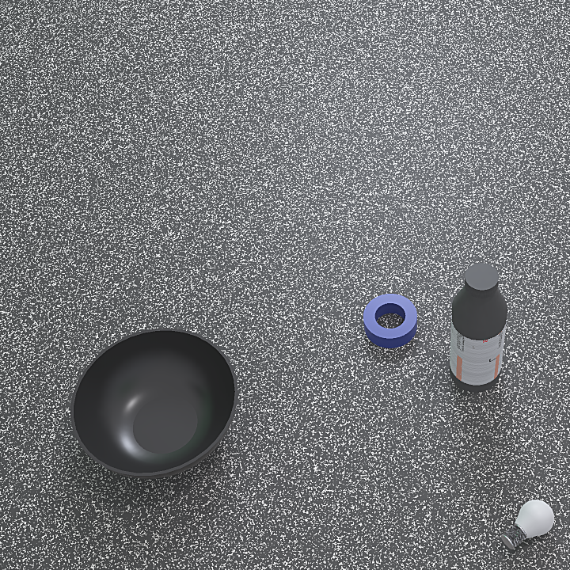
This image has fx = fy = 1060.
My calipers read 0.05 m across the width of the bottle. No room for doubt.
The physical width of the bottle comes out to 0.05 m.
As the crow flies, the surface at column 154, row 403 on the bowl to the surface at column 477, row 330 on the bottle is 0.34 m.
